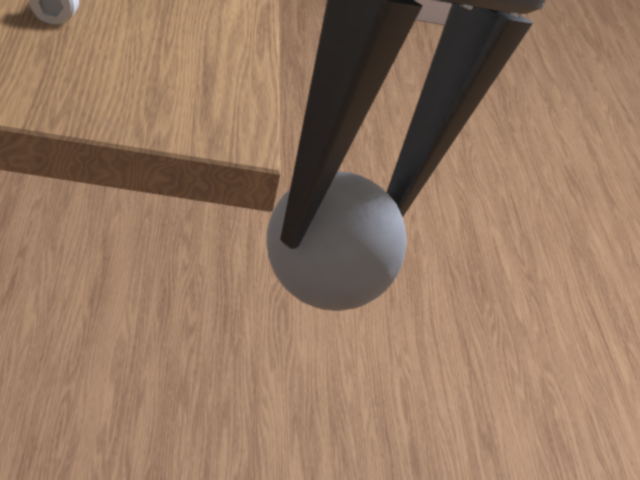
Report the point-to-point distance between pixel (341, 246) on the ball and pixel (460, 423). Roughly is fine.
around 135 centimetres

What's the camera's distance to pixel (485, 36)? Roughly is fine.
around 51 centimetres

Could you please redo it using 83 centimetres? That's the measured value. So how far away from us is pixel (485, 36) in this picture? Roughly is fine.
83 centimetres

